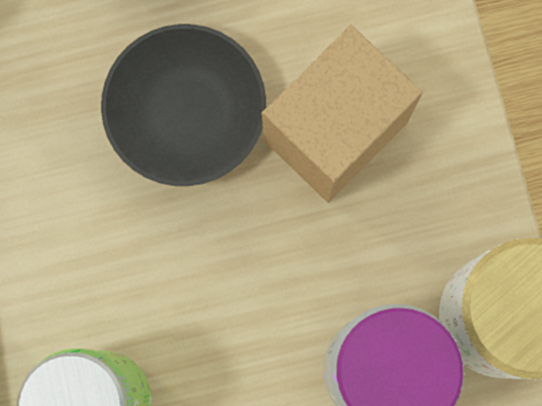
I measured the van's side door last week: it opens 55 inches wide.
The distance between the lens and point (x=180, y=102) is 32 inches.
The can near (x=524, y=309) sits 27.1 inches from the camera.
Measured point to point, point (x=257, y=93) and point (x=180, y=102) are 2.1 inches apart.
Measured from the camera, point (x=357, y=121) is 28.2 inches away.
